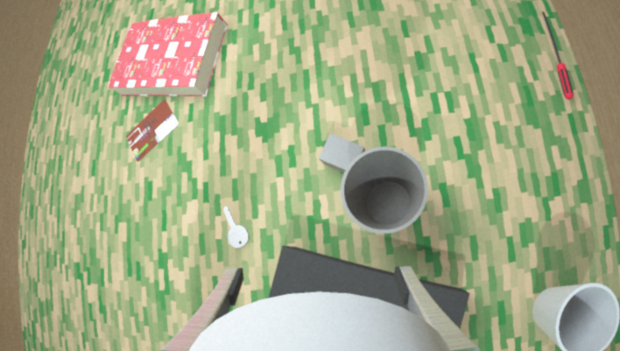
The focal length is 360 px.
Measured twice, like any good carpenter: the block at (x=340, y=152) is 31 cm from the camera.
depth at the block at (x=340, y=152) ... 31 cm
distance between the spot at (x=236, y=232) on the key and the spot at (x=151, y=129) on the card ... 16.6 cm
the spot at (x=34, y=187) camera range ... 44.4 cm
